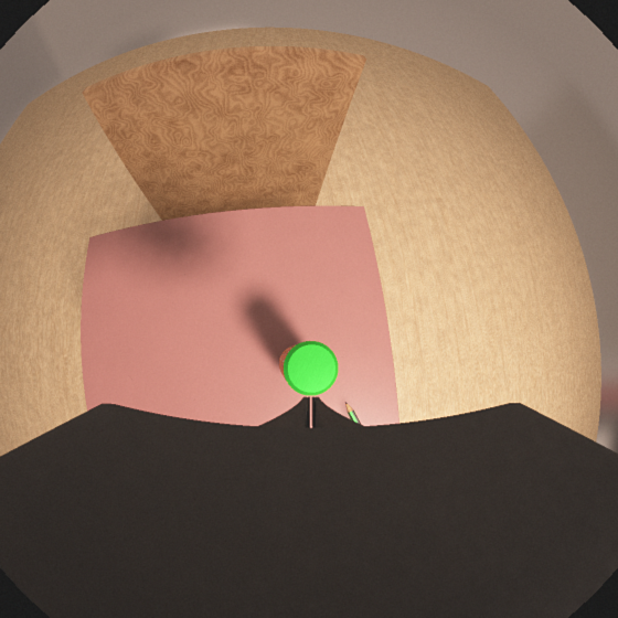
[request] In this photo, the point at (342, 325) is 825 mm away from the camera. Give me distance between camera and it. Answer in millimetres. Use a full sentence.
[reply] Along the camera's viewing axis, the point at (342, 325) is 825 mm out.
